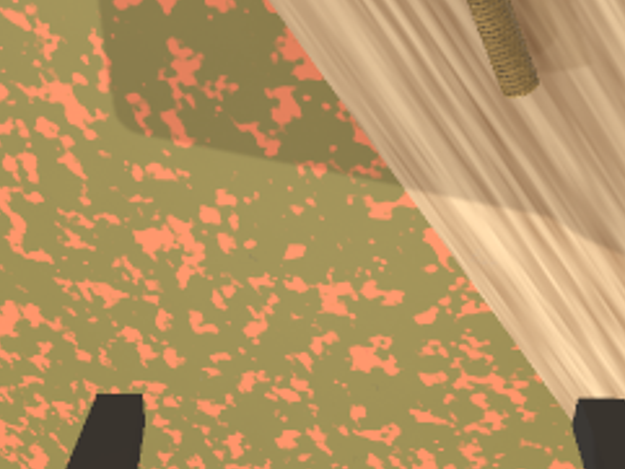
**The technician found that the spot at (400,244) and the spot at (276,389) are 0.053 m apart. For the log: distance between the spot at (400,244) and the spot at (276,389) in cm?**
5.3 centimetres

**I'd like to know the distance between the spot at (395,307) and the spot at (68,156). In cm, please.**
around 7.1 centimetres

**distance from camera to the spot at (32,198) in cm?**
around 20.4 centimetres

